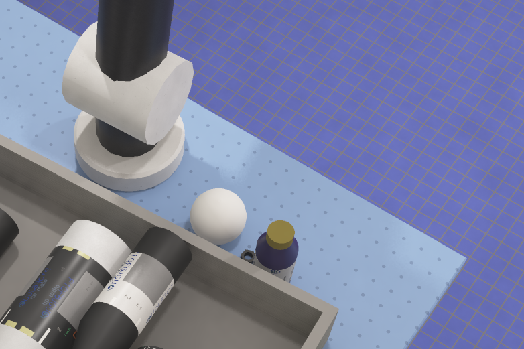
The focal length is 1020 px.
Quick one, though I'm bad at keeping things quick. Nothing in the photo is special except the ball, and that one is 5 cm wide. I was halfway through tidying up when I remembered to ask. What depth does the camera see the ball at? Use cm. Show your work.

True size = 5.0 cm (from the question)
Endpoints: (194, 203), (243, 228)
Apparent size = √((243 - 194)² + (228 - 203)²) = 55 px
Distance from the camera = focal length × true size / apparent size = 1020 × 5.0 / 55 = 92.7 cm
